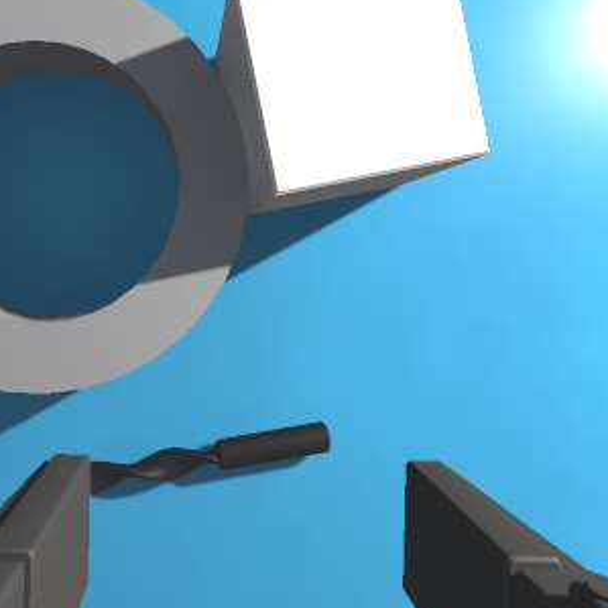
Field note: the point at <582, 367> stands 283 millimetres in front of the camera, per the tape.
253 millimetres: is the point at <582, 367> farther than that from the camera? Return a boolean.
True
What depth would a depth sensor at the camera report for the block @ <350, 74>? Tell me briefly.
Depth: 179 millimetres.
